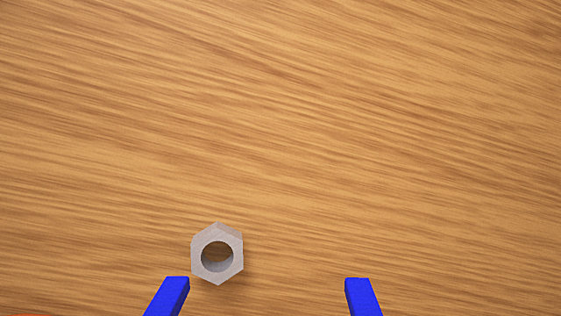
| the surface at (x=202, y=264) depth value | 0.19 metres |
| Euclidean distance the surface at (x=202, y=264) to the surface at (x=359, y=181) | 0.12 metres |
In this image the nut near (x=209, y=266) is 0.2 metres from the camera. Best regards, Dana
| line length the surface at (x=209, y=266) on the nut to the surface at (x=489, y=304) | 0.22 metres |
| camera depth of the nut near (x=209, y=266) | 0.2 metres |
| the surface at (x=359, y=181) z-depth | 0.22 metres |
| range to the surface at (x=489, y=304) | 0.25 metres |
